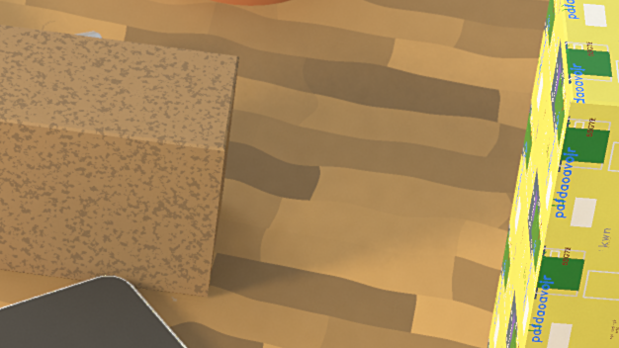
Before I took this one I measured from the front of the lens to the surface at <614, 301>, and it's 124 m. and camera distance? That 124 m doesn't fit this picture. I'd estimate 124 centimeters.
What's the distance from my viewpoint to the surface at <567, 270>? 123 centimeters
